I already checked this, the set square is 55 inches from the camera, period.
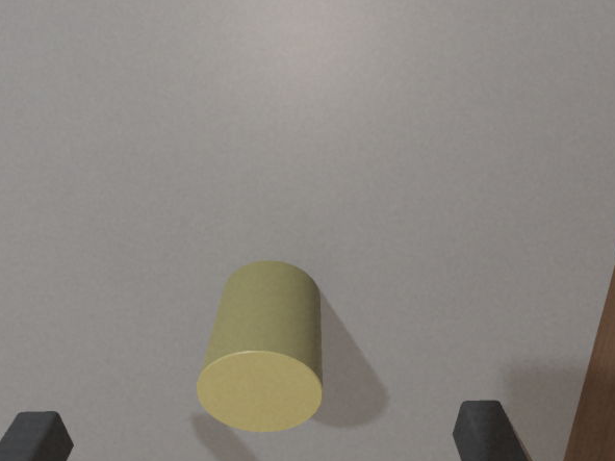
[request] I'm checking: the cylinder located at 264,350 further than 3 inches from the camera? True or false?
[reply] True.
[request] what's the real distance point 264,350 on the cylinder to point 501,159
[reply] 3 inches.
